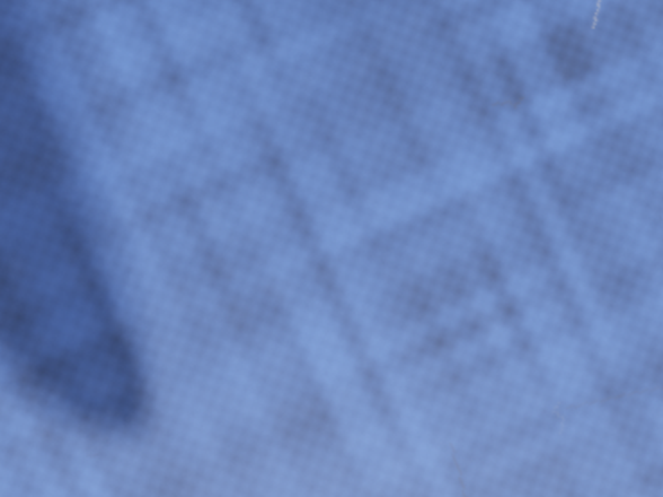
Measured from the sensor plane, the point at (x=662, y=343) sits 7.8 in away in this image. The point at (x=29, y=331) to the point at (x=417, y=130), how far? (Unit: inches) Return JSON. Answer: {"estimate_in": 3}
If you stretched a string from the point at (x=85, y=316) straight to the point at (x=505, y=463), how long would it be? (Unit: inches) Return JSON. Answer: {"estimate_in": 3.1}
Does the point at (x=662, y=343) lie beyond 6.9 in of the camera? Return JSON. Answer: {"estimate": true}
